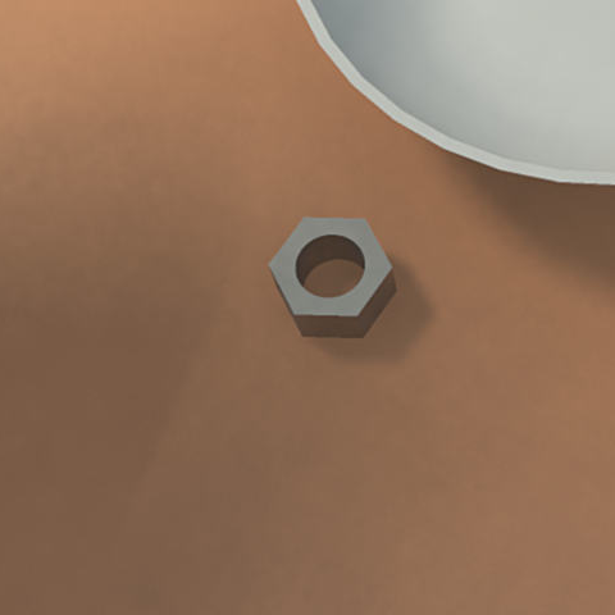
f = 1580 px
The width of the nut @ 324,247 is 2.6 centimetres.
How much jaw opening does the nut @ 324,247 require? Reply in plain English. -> The span of the nut @ 324,247 from edge to edge is 2.6 centimetres.
